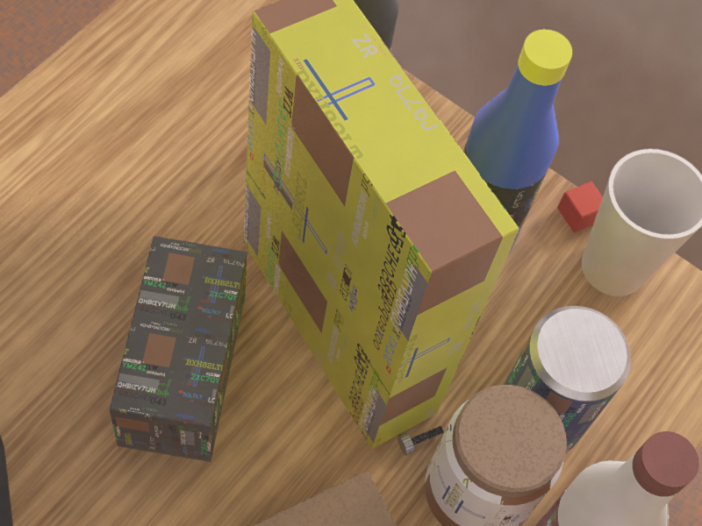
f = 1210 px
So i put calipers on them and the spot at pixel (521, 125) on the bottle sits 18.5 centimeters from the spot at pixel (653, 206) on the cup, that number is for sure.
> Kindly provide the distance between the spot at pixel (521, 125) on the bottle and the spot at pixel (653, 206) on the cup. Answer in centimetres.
18.5 centimeters, going by the figure you gave.
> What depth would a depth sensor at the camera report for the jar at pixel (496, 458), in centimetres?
79.4 centimeters.
